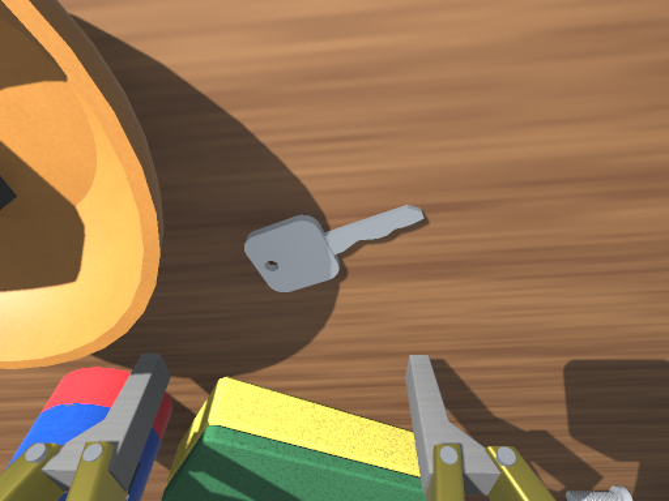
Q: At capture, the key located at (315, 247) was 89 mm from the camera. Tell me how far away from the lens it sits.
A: 89 mm.
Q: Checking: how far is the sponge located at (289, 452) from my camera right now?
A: Approx. 115 mm.
